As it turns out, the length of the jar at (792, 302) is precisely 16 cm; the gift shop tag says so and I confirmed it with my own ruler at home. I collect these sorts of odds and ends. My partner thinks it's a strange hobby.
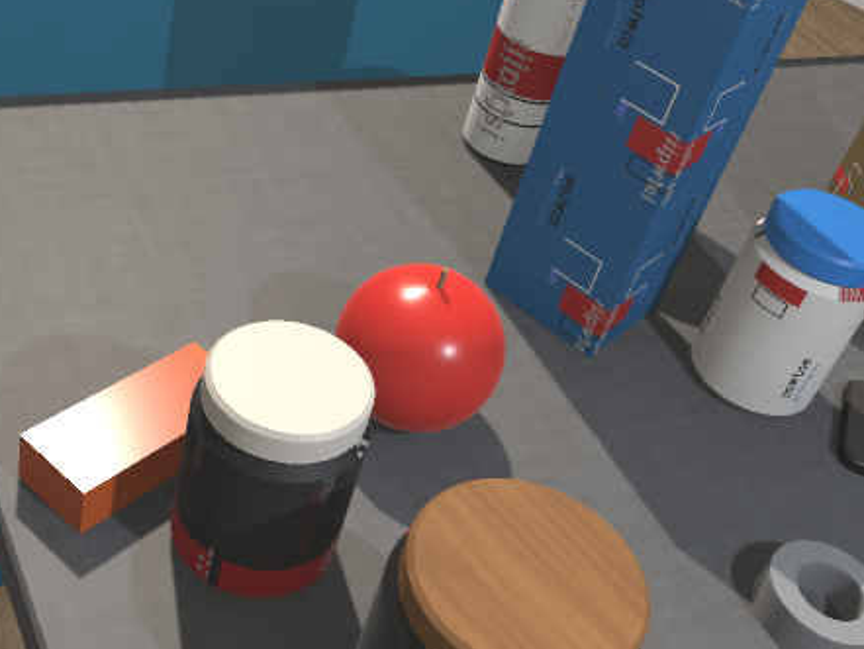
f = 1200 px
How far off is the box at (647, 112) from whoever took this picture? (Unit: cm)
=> Depth: 76 cm.
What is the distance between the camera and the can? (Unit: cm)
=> It's 96 cm away.
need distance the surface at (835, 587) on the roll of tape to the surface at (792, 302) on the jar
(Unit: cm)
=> It comes to 19 cm.
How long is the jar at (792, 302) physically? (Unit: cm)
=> That's given as 16 cm.
